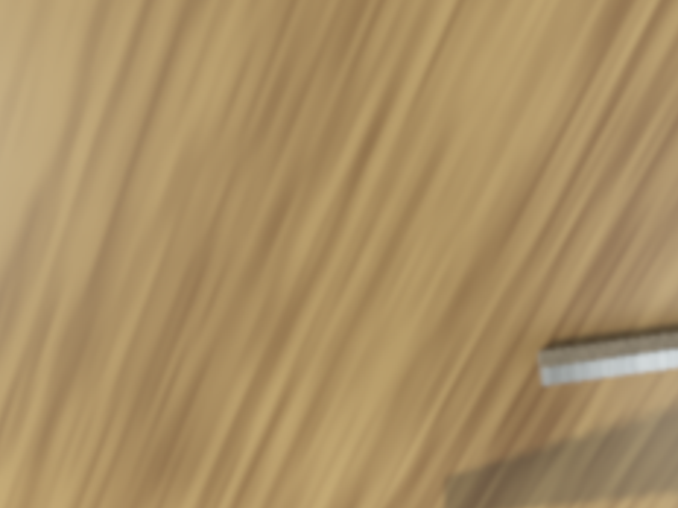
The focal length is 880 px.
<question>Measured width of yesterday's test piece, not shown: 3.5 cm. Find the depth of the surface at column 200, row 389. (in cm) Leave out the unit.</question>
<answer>13.9</answer>
